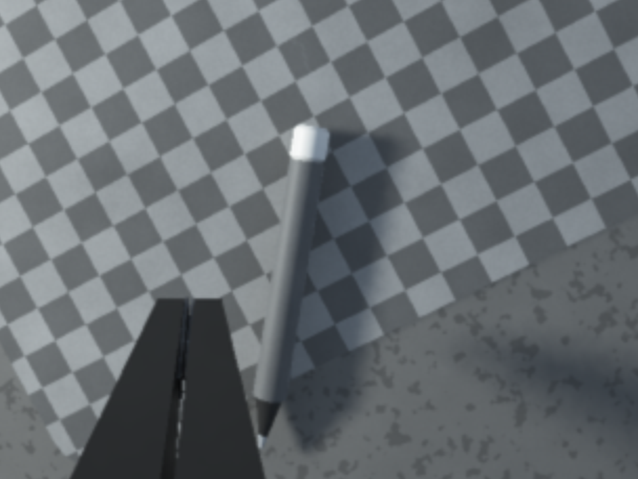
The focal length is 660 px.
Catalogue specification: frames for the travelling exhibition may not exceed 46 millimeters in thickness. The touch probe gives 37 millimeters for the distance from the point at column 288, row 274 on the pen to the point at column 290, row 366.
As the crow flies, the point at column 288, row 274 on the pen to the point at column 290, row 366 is 37 millimeters.
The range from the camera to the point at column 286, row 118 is 253 millimeters.
